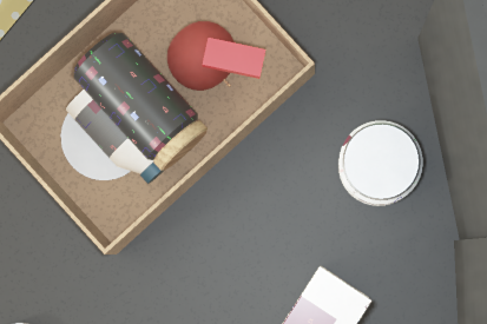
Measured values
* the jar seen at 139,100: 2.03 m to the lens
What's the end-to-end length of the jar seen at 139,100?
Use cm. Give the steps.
Distance ≈ 203.0 cm (your figure)
Endpoints: (91, 48), (187, 152)
Span in pixels = √((187 - 91)² + (152 - 48)²) = 142 px
Focal length ≈ 1910 px
True span = distance · span in pixels / focal length = 203.0 · 142 / 1910 = 15.1 cm
